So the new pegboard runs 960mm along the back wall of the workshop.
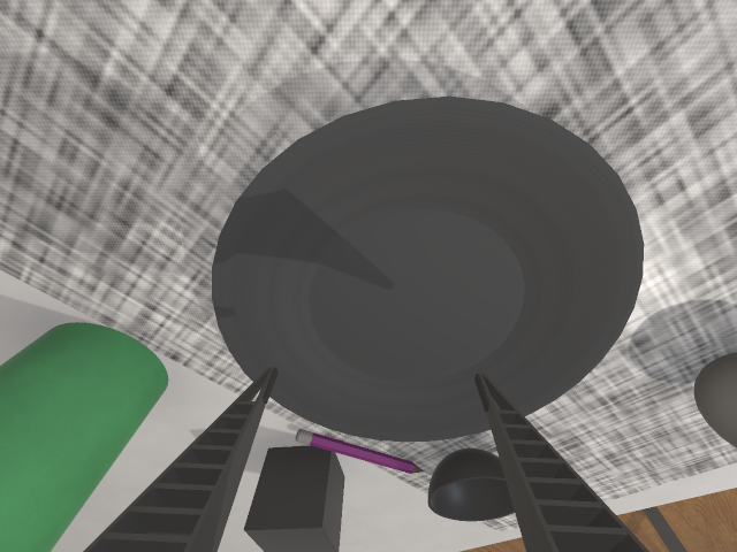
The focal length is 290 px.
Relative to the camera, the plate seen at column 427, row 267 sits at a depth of 165mm.
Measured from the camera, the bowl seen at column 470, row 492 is 282mm away.
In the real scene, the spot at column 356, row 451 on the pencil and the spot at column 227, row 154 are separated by 254mm, point to point.
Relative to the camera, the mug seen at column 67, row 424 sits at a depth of 156mm.
